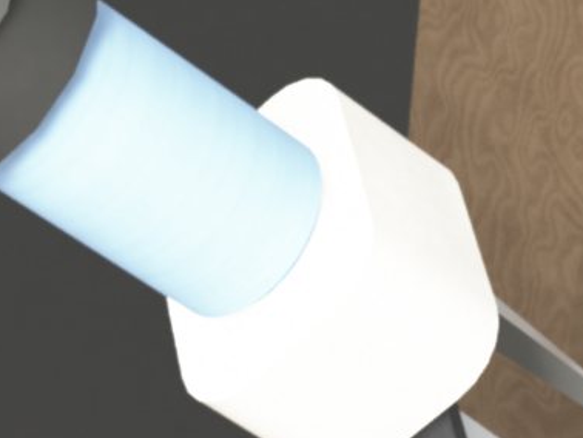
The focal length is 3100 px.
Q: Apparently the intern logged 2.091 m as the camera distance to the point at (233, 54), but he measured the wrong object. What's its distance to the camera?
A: Approximately 3.114 m
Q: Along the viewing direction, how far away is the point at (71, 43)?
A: Approximately 0.636 m
